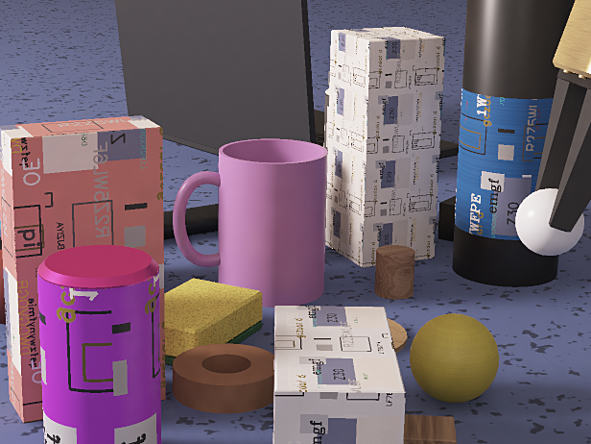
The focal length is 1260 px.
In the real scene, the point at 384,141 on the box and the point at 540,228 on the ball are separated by 328 millimeters, point to point.
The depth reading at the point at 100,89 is 1843 millimeters.
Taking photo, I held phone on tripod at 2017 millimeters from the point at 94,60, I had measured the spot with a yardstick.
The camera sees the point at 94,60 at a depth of 2017 millimeters.
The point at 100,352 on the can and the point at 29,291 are 97 millimeters apart.
